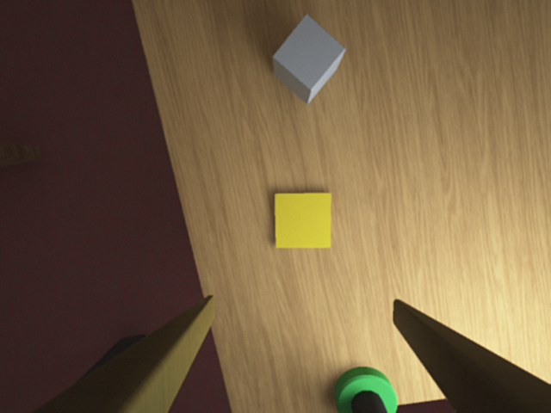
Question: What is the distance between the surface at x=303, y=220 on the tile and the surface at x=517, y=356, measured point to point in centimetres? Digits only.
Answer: 37.8

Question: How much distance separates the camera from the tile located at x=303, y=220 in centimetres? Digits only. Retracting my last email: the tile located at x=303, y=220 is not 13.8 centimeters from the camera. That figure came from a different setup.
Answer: 36.1

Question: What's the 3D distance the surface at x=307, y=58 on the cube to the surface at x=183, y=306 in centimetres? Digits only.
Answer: 138.8

